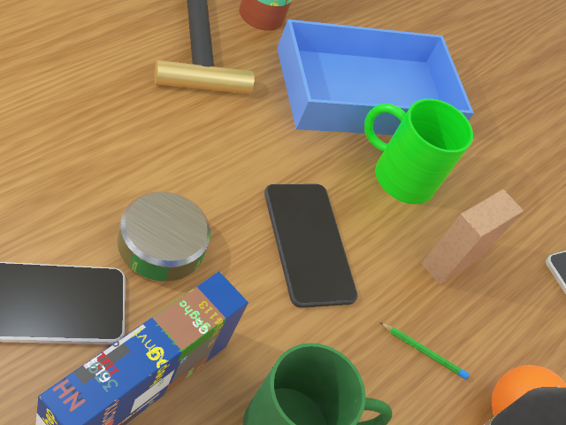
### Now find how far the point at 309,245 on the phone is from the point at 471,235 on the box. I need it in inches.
6.3

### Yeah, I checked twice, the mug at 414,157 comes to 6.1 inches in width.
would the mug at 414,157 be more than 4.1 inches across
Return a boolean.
True

